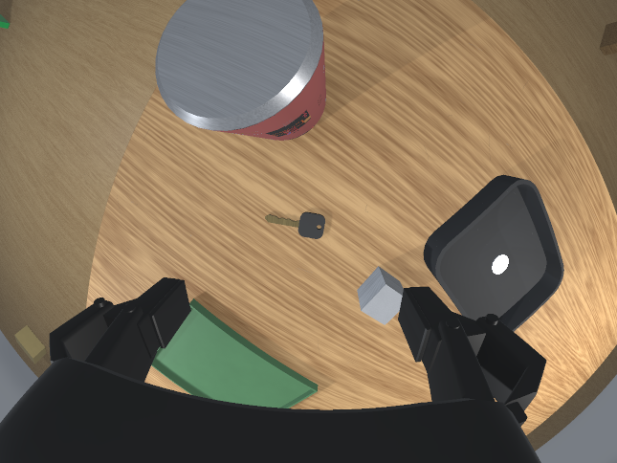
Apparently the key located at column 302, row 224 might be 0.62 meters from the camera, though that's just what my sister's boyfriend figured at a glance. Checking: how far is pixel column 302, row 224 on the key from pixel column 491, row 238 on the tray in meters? I get 0.174 metres.
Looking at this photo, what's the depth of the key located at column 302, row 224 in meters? The key located at column 302, row 224 sits about 0.213 metres away.
